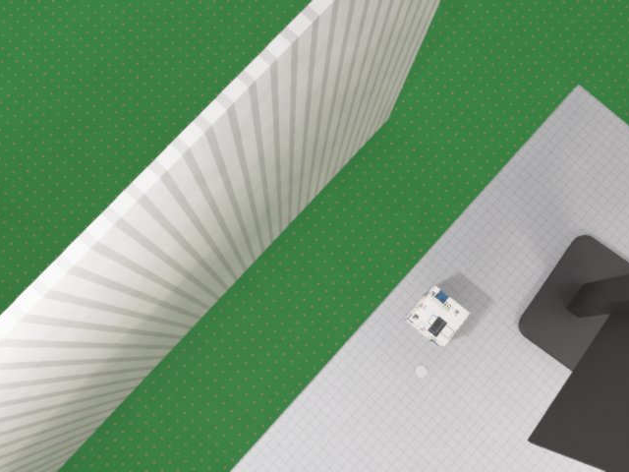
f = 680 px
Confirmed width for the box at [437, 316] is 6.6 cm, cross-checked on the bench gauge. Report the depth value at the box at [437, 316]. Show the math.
Actual size = 6.6 cm (from the question)
Opposite edges: (419, 302), (455, 331)
Apparent size = √((455 - 419)² + (331 - 302)²) = 46 px
Distance from the camera = focal length · actual size / apparent size = 680 · 6.6 / 46 = 97.6 cm
